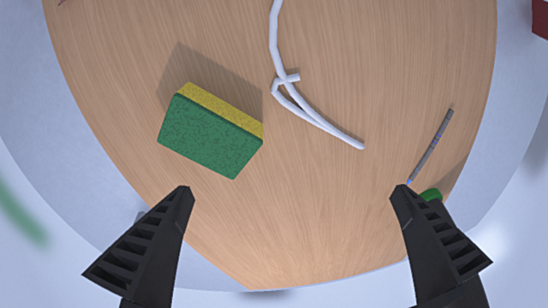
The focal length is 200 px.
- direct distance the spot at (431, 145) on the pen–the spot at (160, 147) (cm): 35.9
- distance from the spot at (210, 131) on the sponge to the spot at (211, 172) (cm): 9.1
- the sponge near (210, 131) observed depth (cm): 16.1
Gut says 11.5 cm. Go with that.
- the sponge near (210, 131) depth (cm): 16.1
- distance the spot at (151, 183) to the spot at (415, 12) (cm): 38.9
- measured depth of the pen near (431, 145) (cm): 21.5
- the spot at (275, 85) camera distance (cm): 16.8
